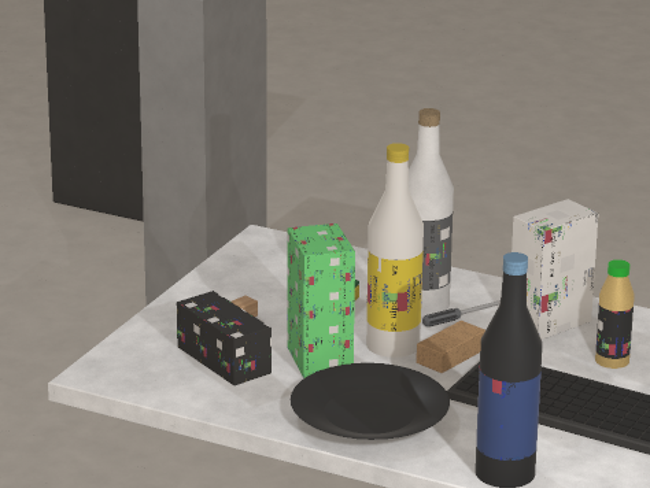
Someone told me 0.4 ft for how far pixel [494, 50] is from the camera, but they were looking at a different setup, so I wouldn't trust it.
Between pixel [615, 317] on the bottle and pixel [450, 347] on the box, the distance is 0.8 ft.
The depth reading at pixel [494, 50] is 20.3 ft.
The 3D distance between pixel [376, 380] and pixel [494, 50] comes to 10.9 ft.
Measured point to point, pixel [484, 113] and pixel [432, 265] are 8.6 ft apart.
